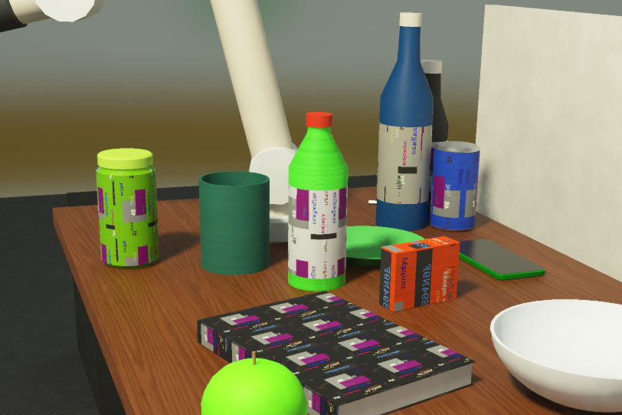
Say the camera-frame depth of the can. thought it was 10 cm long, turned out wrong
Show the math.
Real size: about 12.9 cm
Opposite edges: (452, 232), (457, 141)
Size in pixels = sqrt((457 - 452)^2 + (232 - 141)^2) = 91 px
Focal length: about 930 px
Depth = focal length * real size / size in pixels = 930 * 12.9 / 91 = 131.8 cm
